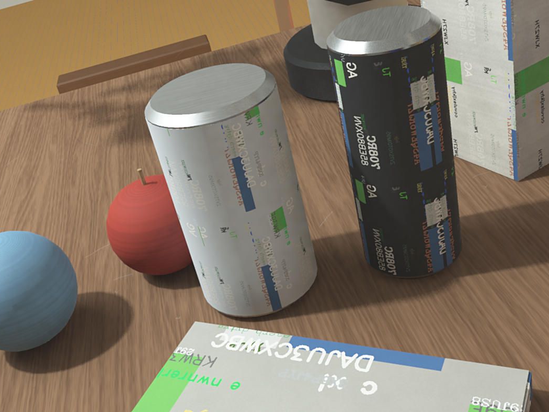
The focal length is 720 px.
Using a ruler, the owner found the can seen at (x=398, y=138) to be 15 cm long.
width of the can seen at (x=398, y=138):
6 cm.
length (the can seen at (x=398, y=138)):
15 cm.
